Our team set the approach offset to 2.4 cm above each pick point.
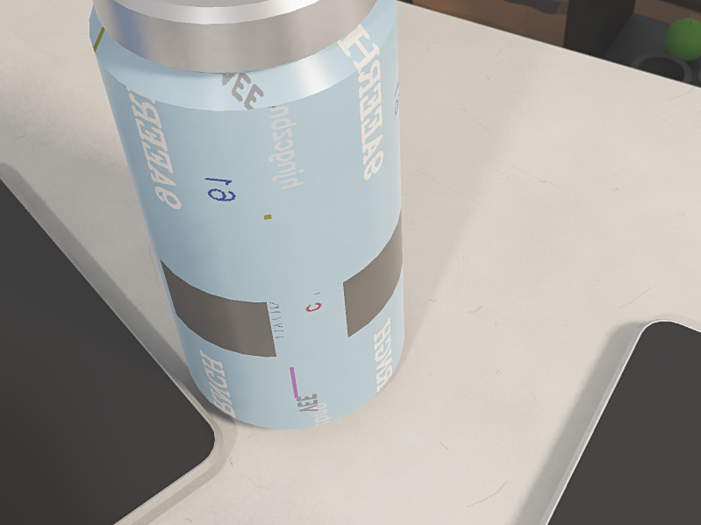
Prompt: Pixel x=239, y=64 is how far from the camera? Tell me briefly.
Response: Approximately 19.2 cm.

